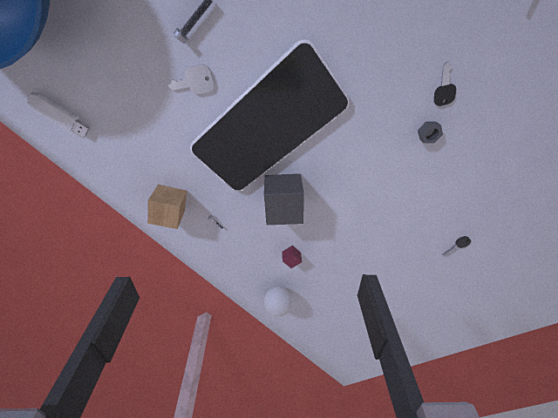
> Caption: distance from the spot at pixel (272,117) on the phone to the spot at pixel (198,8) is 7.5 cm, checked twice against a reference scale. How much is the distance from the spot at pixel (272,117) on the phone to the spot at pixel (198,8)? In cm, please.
7.5 cm.
